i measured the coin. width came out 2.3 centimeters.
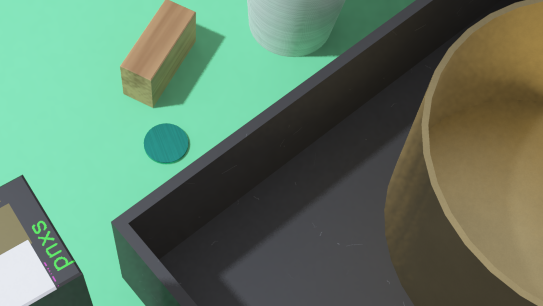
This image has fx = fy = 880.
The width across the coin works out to 2.3 centimeters.
